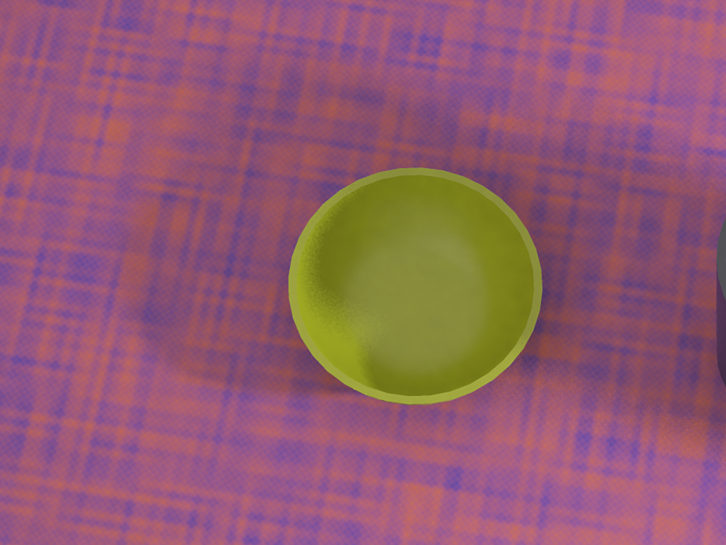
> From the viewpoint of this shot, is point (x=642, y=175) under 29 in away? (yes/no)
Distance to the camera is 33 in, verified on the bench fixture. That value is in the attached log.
no
